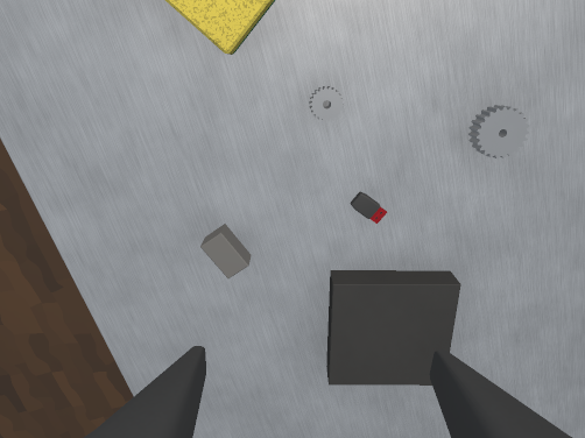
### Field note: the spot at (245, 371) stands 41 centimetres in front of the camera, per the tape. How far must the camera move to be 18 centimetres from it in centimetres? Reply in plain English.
Going by the figure you gave, it's 23 centimetres.

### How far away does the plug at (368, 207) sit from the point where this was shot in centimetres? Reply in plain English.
The depth is 33.2 centimetres.

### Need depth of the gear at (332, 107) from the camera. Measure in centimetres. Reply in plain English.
The camera is 29.1 centimetres from the gear at (332, 107).

